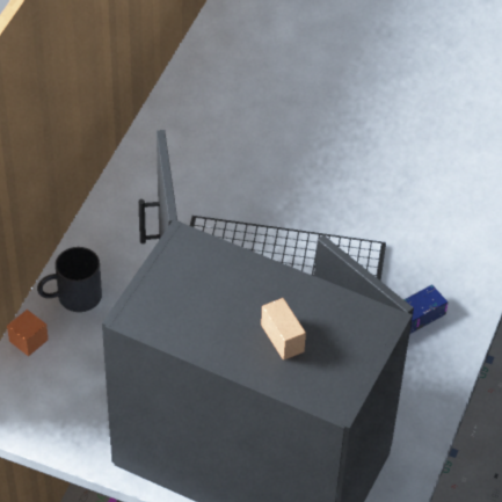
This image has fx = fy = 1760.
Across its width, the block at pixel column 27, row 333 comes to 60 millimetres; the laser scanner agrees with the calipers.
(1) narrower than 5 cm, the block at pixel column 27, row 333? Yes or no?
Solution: No.
